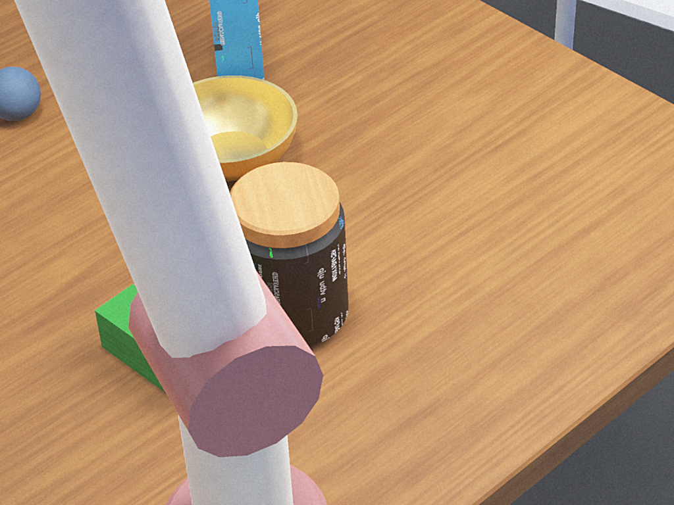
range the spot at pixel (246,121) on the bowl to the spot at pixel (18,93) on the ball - 178 mm
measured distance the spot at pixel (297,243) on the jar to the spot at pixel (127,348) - 140 mm
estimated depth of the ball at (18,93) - 1231 mm
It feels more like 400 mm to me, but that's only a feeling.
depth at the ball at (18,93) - 1231 mm
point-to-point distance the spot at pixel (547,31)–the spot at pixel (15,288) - 1552 mm
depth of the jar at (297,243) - 999 mm
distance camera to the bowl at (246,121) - 1234 mm
